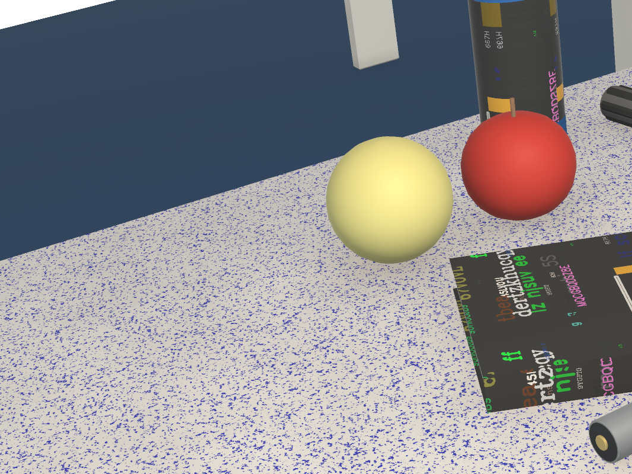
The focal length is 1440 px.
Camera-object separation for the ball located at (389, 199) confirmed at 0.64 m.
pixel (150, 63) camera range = 3.91 m.
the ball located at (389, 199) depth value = 0.64 m.
